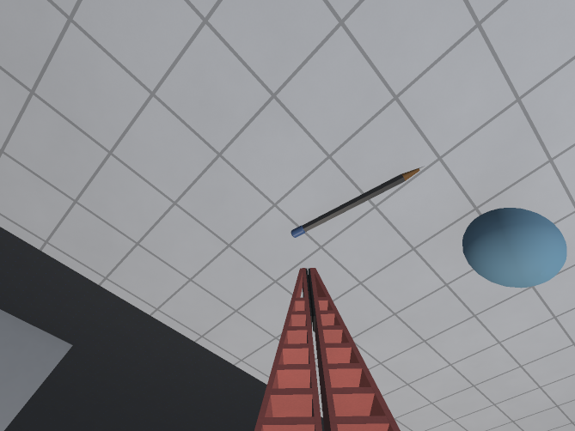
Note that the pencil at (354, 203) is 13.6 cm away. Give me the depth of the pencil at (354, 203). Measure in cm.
13.6
